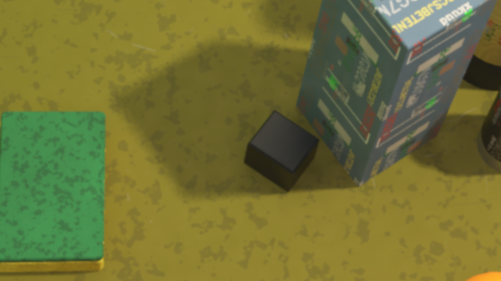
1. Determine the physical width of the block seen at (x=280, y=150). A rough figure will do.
About 4 cm.
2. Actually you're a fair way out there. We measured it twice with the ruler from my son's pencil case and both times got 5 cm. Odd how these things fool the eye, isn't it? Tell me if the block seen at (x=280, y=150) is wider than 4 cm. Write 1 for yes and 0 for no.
1
